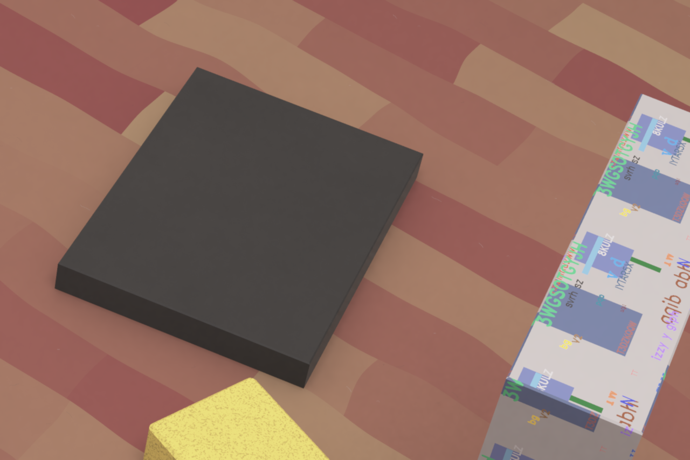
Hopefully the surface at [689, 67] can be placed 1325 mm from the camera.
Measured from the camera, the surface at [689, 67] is 1465 mm away.
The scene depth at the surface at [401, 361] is 1218 mm.
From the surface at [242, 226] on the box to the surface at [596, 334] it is 433 mm.
